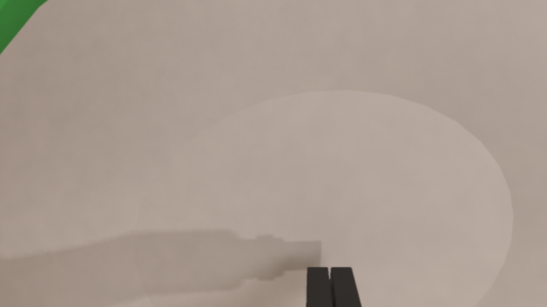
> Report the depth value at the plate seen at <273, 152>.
0.129m
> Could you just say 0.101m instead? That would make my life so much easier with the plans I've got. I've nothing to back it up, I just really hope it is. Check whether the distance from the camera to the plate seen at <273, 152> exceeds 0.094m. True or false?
true
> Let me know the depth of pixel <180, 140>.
0.125m
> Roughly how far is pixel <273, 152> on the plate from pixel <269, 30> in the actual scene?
0.038m
